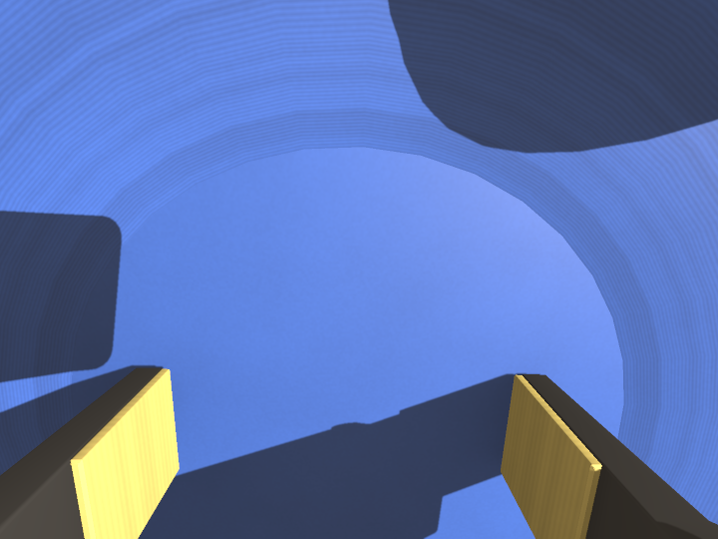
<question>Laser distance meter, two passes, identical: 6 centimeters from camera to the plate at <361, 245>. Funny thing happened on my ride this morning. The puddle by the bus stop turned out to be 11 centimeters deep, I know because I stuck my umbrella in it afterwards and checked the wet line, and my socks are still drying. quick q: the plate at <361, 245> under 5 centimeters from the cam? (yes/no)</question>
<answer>no</answer>
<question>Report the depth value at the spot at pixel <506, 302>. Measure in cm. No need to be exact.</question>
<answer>6</answer>
